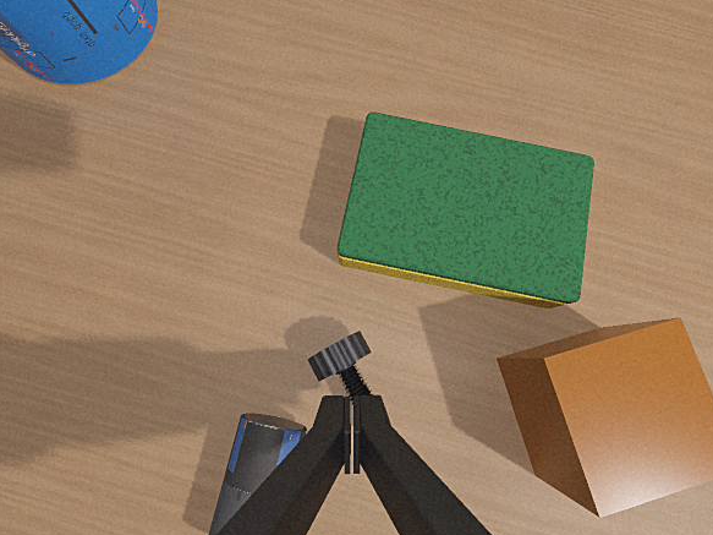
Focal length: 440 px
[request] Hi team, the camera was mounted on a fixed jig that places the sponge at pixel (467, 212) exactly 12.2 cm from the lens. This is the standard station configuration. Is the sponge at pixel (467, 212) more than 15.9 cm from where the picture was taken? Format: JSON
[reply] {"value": false}
